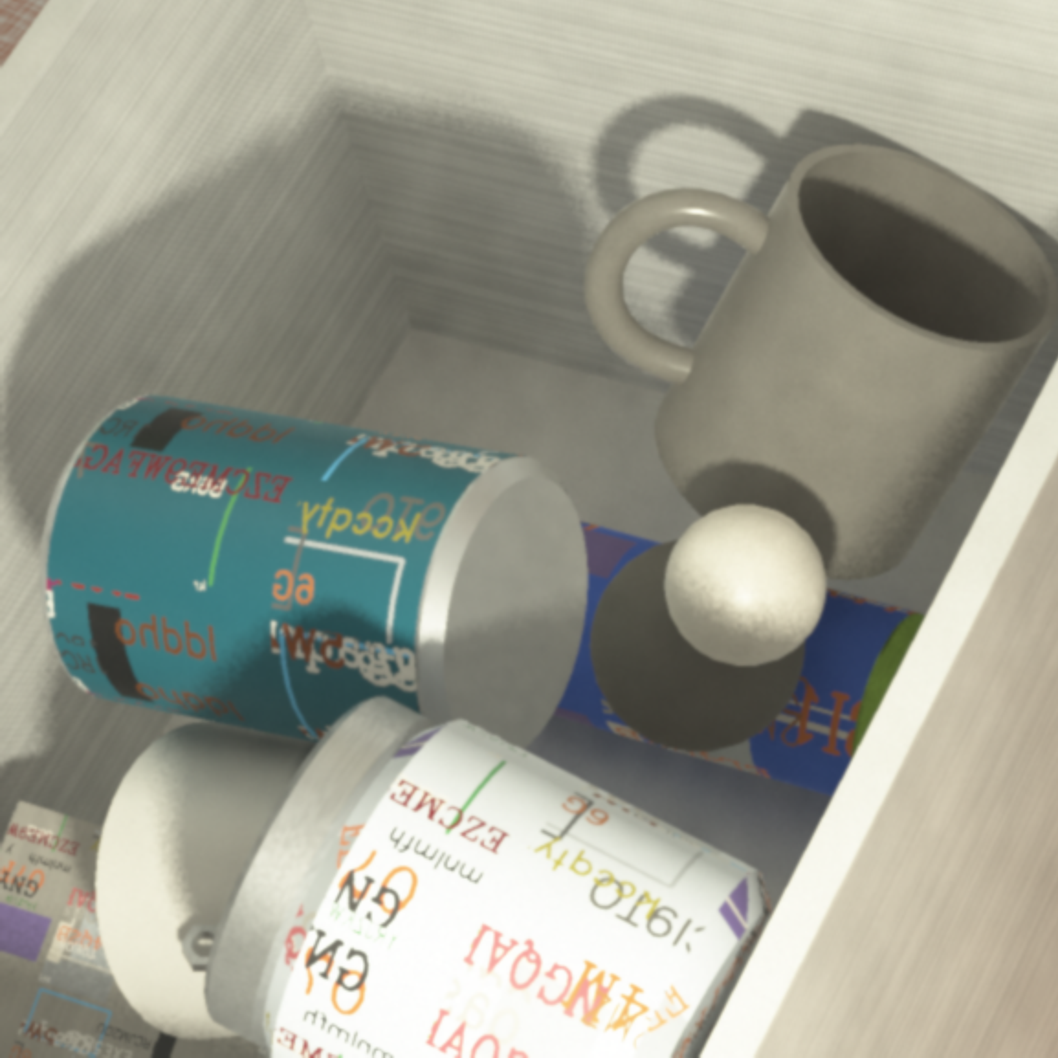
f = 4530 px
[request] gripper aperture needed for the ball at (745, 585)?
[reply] 1.5 inches
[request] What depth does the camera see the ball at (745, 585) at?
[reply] 43.5 inches
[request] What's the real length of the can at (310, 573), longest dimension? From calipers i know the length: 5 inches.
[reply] 5 inches
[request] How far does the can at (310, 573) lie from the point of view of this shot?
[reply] 40.2 inches
